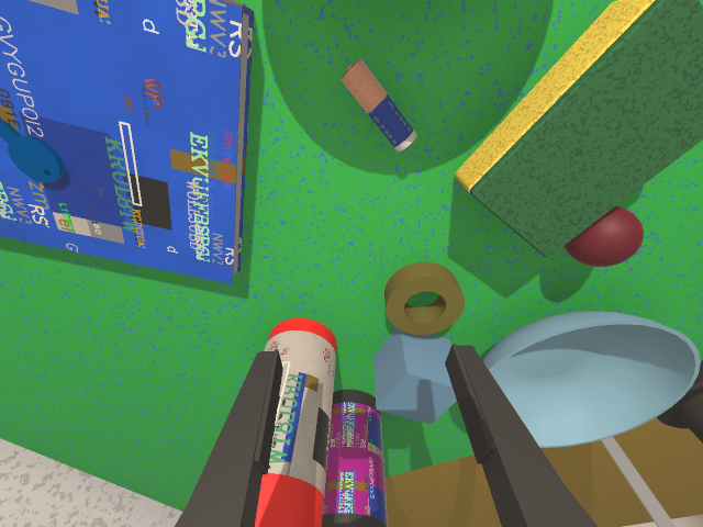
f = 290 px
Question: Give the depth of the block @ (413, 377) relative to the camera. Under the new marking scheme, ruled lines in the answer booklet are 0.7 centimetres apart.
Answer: 21.8 centimetres

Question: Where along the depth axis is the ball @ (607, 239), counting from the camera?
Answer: 17.1 centimetres

